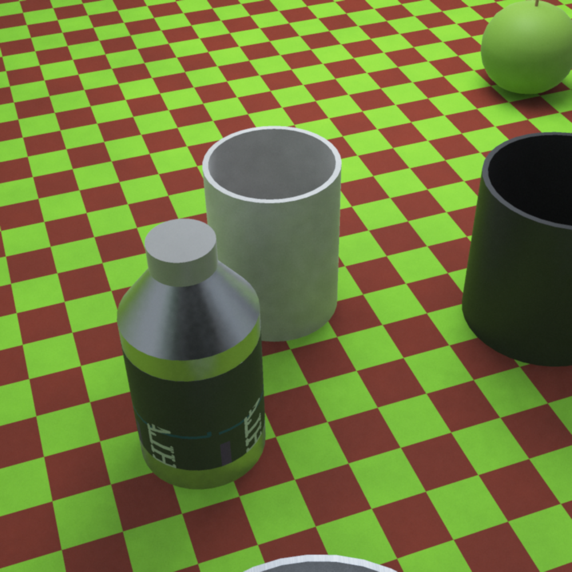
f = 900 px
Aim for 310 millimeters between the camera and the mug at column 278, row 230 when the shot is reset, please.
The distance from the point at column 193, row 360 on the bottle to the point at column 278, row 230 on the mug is 108 millimeters.
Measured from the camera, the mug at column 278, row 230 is 461 millimeters away.
